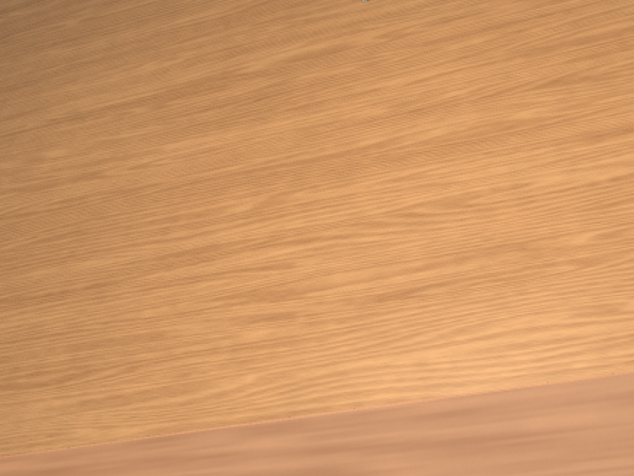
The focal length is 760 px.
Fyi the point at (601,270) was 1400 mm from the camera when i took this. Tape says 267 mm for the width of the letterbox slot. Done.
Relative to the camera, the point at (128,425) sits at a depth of 1429 mm.
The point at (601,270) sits 1400 mm from the camera.
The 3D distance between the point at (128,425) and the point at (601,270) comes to 924 mm.
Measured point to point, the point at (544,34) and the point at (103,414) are 1319 mm apart.
